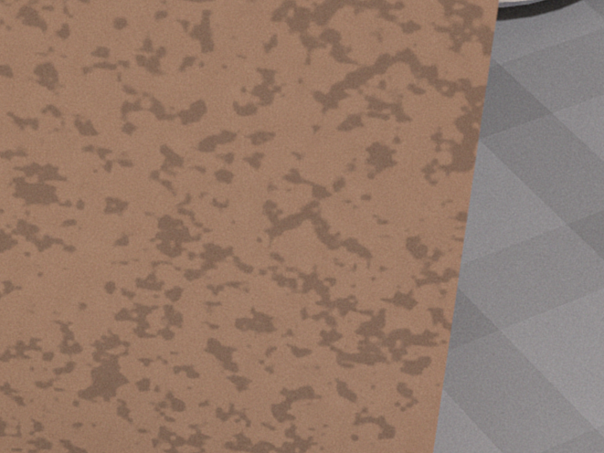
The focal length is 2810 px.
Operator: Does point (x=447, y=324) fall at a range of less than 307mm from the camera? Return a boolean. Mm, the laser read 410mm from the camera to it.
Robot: false
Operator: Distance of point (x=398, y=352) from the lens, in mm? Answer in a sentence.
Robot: In camera coordinates, point (x=398, y=352) has a depth of 414mm.
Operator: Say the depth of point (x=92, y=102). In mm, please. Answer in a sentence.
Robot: Measured from the camera, point (x=92, y=102) is 388mm away.
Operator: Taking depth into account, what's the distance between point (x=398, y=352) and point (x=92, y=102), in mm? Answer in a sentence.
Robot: In the real scene, point (x=398, y=352) and point (x=92, y=102) are separated by 62mm, point to point.
